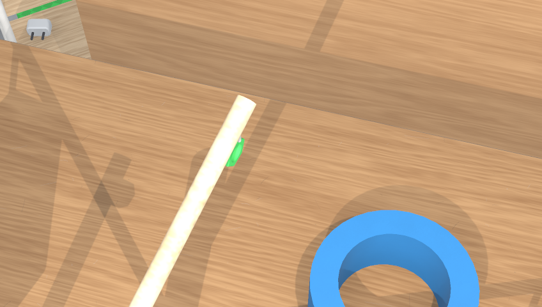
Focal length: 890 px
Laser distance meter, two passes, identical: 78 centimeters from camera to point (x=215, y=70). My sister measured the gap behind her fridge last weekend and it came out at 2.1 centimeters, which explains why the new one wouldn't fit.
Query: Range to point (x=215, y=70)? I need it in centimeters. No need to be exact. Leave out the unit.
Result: 78
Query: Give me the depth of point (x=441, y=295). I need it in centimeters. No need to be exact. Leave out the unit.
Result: 45
